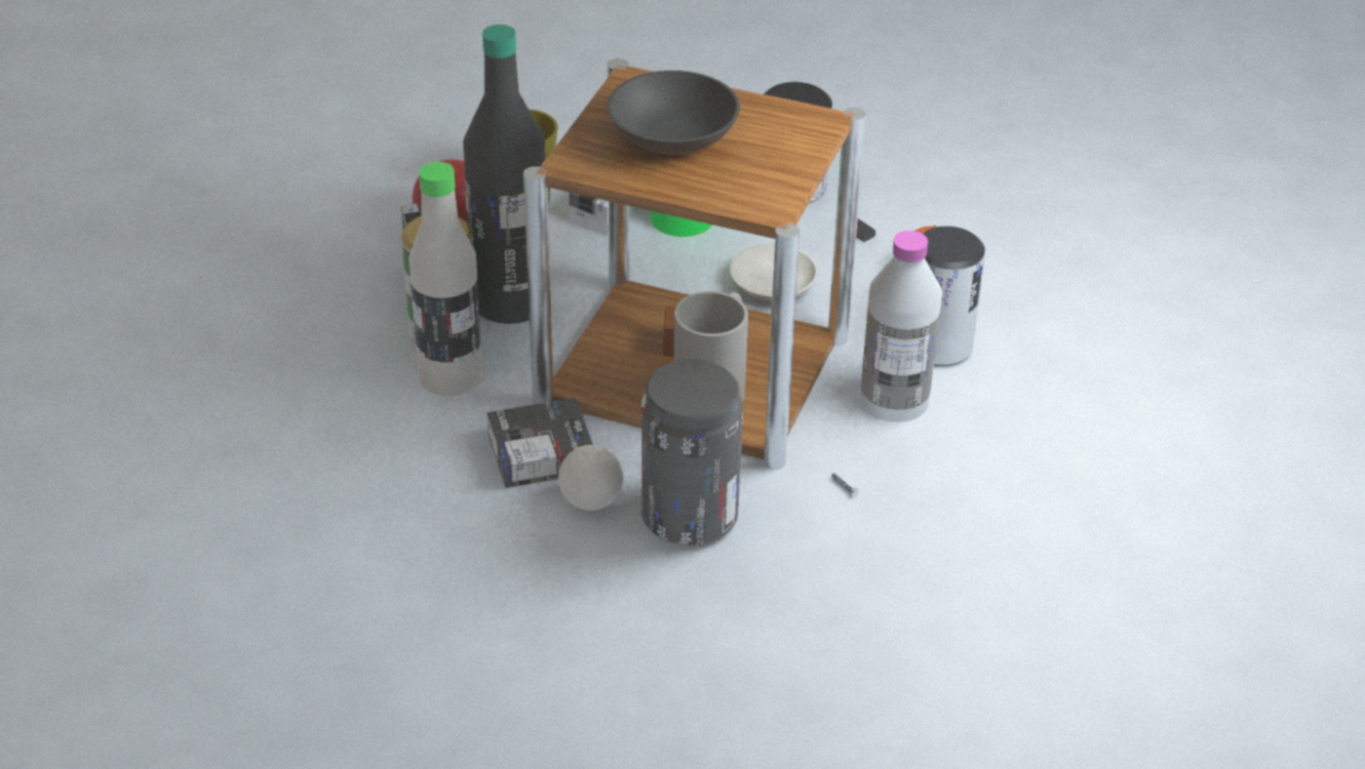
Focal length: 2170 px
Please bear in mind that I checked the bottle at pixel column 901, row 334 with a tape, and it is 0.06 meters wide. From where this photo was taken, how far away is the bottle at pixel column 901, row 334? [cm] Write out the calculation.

Physical size ~ 6.0 cm (given)
Endpoints: (866, 322), (937, 329)
Size in pixels = sqrt((937 - 866)**2 + (329 - 322)**2) = 71 px
Depth = focal length * physical size / size in pixels = 2170 * 6.0 / 71 = 183.4 cm
